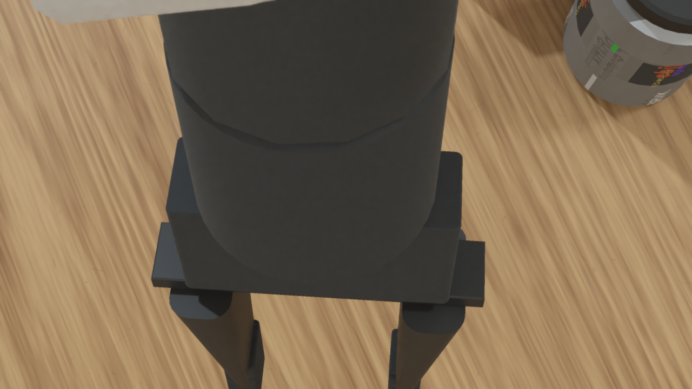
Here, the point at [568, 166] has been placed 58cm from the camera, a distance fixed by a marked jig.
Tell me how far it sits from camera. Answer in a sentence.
The depth of the point at [568, 166] is 58cm.

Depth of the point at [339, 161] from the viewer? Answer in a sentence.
The camera sees the point at [339, 161] at a depth of 21.8cm.

